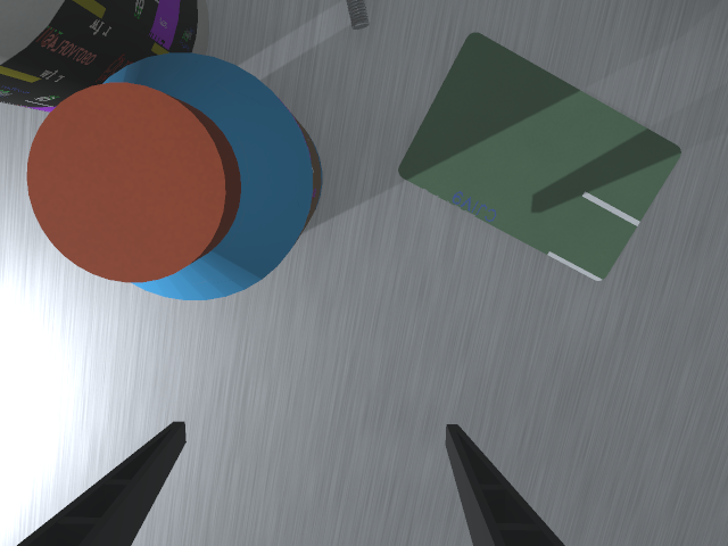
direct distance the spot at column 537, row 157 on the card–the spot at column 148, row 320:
0.152 meters
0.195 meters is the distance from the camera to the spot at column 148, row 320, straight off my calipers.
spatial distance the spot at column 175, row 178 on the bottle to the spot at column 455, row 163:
0.127 meters
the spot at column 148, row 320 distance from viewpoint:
0.195 meters
